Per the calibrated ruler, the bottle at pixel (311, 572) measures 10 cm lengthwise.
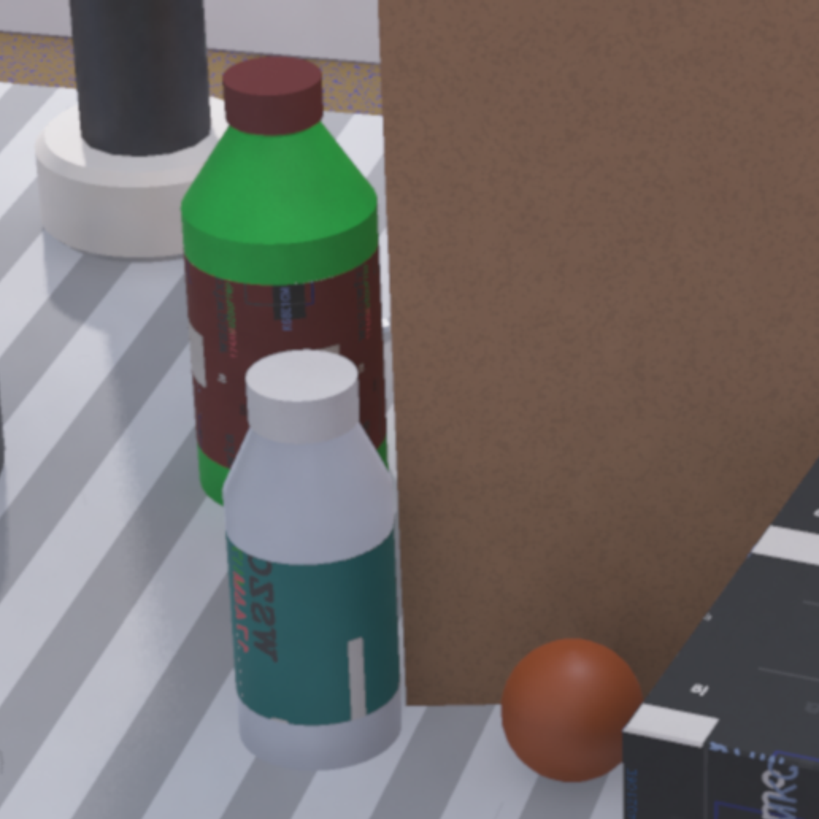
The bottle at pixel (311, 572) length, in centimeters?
10 cm
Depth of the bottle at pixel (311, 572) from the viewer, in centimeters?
86.7 cm
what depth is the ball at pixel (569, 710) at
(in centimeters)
86.8 cm
